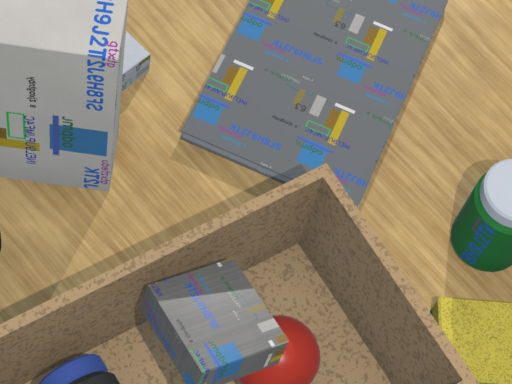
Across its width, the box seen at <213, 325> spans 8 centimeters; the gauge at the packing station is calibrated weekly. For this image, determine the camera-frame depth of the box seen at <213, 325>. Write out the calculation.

Physical size = 8.0 cm, as given
Edges: (166, 352), (258, 296)
Size in pixels = √((258 − 166)² + (352 − 296)²) = 108 px
Focal length ≈ 1310 px
Distance from the camera = focal length × physical size / size in pixels = 1310 × 8.0 / 108 = 97.0 cm
